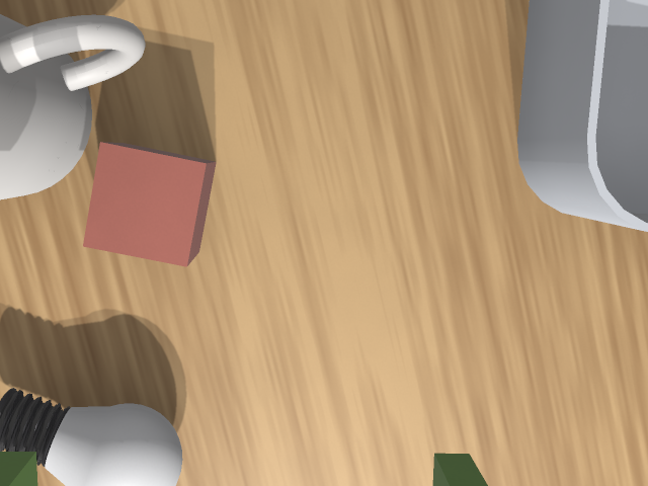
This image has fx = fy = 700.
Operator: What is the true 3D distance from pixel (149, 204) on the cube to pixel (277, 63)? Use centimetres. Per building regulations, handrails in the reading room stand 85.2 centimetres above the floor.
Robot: 8.4 cm
